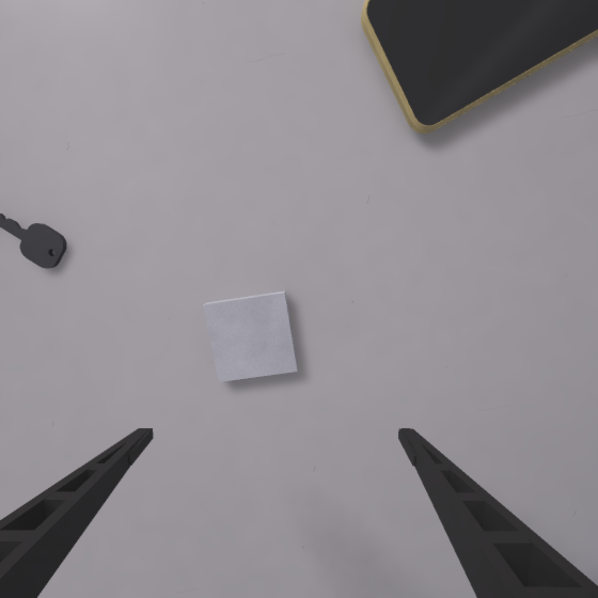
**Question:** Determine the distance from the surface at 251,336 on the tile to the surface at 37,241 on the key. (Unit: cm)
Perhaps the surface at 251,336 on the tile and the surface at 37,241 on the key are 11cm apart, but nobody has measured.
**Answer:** 13.2

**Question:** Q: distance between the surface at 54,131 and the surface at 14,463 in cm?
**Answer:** 20.6

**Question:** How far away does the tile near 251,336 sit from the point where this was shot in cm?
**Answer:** 19.7

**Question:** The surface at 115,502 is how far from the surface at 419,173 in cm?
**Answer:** 27.5

